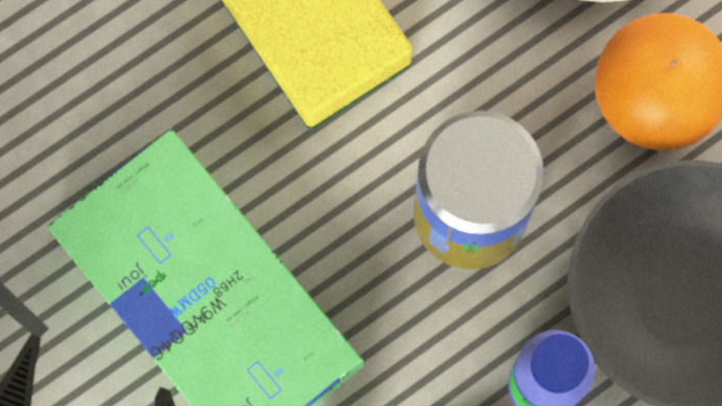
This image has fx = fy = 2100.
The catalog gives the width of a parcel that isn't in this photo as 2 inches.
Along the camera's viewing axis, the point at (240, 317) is 46.1 inches out.
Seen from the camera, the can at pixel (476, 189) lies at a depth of 43.2 inches.
